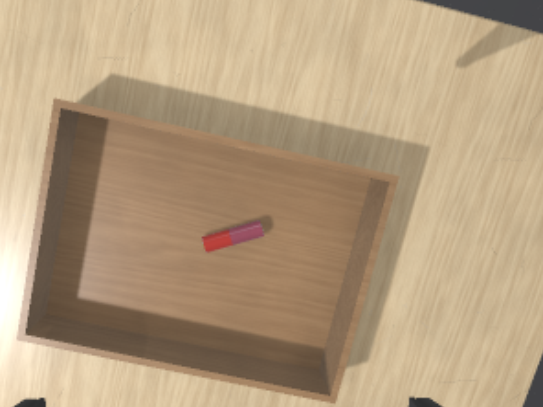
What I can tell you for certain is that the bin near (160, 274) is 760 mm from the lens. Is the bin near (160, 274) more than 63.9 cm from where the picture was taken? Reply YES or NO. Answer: YES
